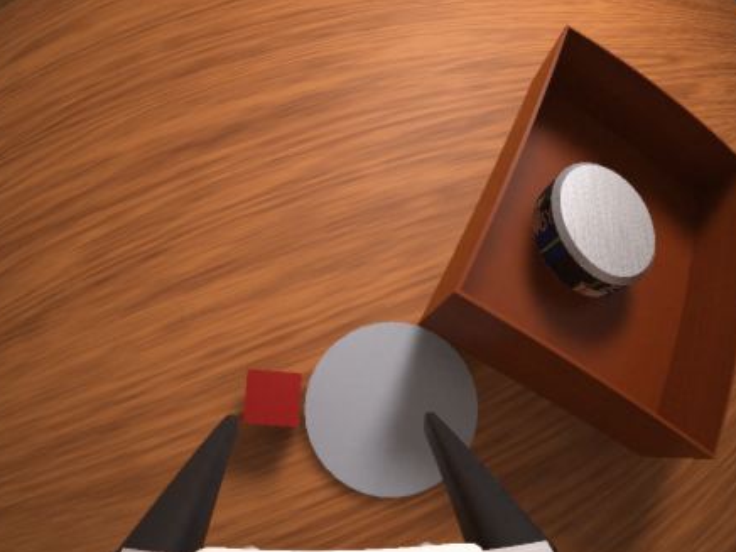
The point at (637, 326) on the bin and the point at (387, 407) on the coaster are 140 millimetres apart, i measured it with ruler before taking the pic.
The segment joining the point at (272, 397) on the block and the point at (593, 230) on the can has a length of 156 millimetres.
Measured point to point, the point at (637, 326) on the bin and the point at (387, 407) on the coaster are 140 millimetres apart.
